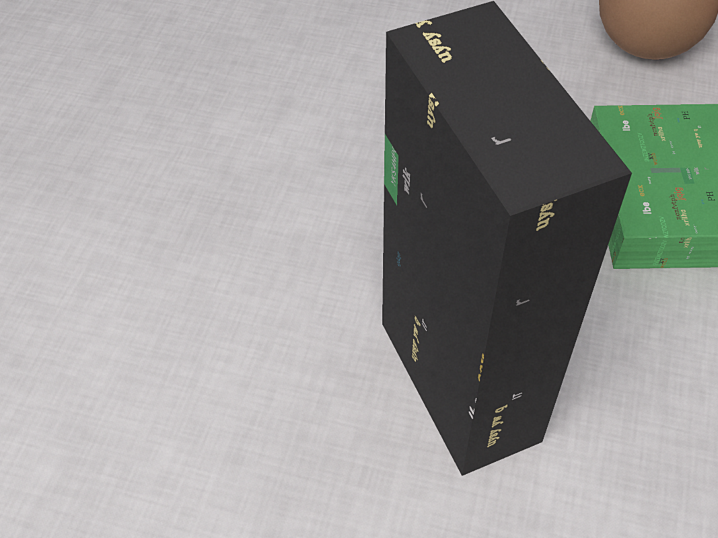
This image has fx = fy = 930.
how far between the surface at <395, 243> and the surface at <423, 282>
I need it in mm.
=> The distance is about 26 mm.
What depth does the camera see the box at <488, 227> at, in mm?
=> It's about 271 mm away.
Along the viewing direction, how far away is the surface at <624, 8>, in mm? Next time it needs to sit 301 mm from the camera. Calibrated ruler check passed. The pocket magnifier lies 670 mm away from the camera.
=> I'd say 508 mm.
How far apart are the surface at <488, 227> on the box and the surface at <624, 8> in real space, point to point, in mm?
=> It's about 291 mm.
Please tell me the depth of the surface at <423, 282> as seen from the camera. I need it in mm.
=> Around 352 mm.
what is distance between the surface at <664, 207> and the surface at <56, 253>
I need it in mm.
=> ~299 mm
